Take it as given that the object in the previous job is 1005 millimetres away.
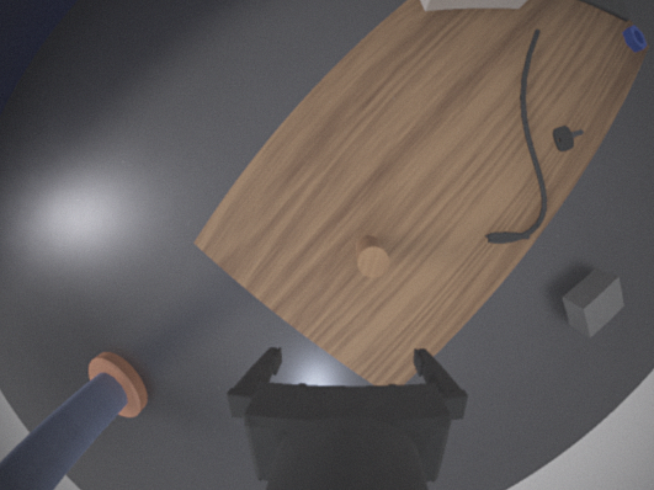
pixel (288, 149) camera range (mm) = 249
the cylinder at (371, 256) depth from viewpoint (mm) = 199
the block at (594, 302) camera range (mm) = 212
